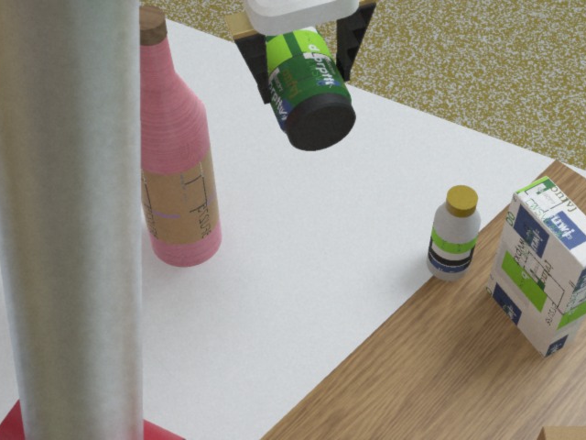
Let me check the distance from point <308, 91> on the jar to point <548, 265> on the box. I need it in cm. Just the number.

26.3

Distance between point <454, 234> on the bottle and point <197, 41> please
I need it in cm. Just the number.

46.9

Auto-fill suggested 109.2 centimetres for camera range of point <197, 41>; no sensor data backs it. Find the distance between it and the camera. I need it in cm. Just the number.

115.2

